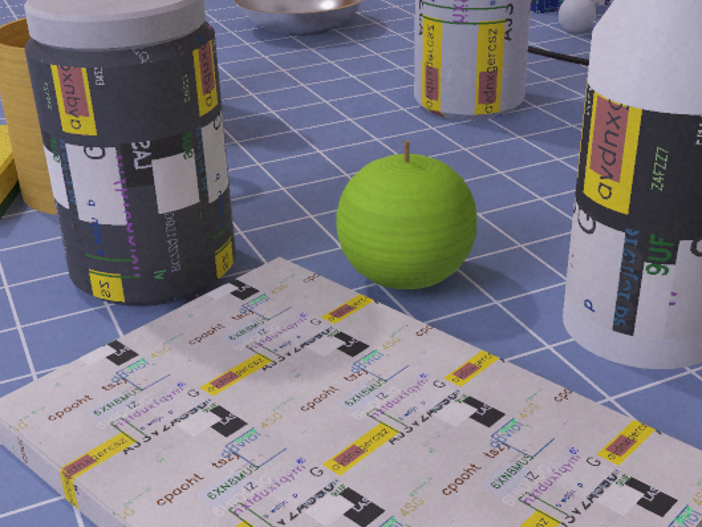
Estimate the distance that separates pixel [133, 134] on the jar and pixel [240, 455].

roughly 15.1 cm

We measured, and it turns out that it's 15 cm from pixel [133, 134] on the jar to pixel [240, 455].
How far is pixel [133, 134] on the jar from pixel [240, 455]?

15 cm

